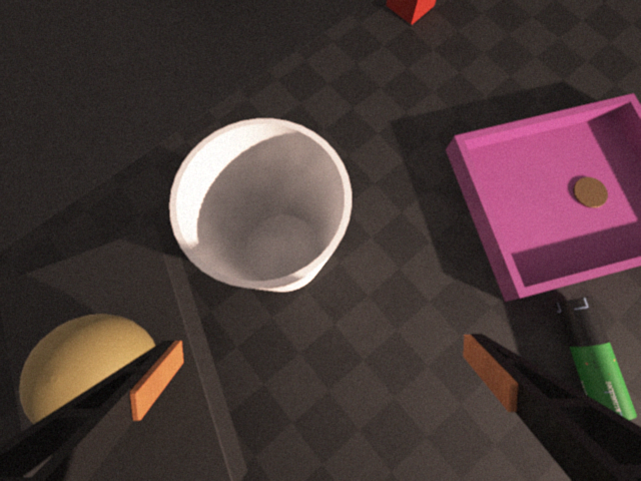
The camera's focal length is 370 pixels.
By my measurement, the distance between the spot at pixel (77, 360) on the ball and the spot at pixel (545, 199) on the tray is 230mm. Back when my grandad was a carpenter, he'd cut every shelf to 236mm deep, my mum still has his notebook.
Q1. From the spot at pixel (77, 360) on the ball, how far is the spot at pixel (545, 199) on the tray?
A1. 230mm

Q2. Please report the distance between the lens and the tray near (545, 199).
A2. approximately 206mm

